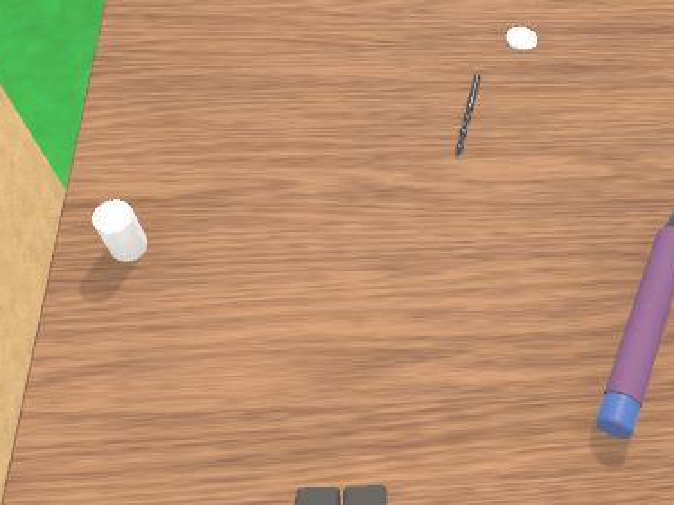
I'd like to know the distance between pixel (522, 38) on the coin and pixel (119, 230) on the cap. about 285 mm
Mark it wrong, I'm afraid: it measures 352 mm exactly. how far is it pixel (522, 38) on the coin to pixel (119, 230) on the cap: 352 mm
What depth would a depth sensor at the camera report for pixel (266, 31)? about 513 mm
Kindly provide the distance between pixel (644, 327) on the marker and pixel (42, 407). about 345 mm
